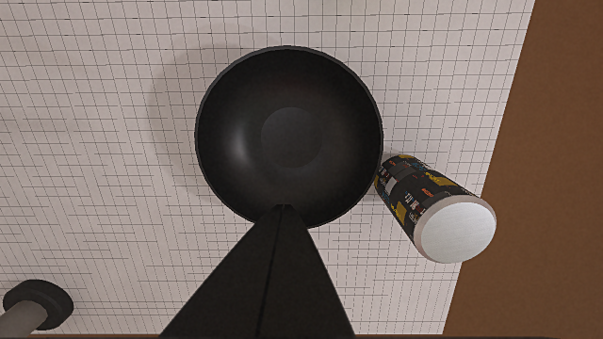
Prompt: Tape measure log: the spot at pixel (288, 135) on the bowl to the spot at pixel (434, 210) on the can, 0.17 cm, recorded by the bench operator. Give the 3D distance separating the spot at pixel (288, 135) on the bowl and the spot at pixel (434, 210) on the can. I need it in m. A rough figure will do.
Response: I think there's been a mix-up: it looks like 0.17 m, not 0.17 cm.

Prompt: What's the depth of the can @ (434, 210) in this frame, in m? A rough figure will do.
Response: The can @ (434, 210) sits about 0.18 m away.

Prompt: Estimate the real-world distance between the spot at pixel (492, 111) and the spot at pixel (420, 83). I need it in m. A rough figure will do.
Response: Around 0.09 m, point to point.

